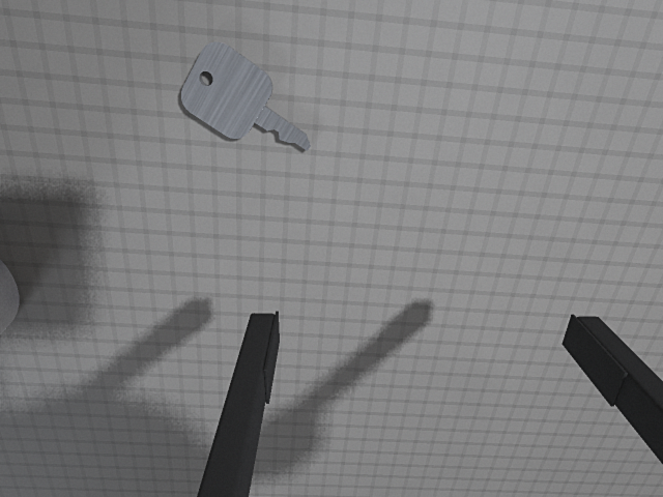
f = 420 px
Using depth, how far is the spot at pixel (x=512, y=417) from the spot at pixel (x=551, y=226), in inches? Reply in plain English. Measured point to point, the spot at pixel (x=512, y=417) and the spot at pixel (x=551, y=226) are 3.7 in apart.
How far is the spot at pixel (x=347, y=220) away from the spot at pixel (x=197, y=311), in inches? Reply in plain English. Between the spot at pixel (x=347, y=220) and the spot at pixel (x=197, y=311), the distance is 2.7 in.
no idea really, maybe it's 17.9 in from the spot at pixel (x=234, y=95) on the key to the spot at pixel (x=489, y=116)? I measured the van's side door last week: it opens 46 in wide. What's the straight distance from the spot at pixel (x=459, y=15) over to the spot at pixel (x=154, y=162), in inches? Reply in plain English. The Euclidean distance from the spot at pixel (x=459, y=15) to the spot at pixel (x=154, y=162) measures 4.1 in.
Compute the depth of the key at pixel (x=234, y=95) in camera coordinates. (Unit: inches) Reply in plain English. The z-distance from the camera to the key at pixel (x=234, y=95) is 4.9 in.
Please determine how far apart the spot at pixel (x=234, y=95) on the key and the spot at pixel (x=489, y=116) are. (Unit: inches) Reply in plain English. Straight-line distance, the spot at pixel (x=234, y=95) on the key to the spot at pixel (x=489, y=116): 3.1 in.
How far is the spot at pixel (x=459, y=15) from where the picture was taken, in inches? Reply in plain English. In camera coordinates, the spot at pixel (x=459, y=15) has a depth of 4.8 in.
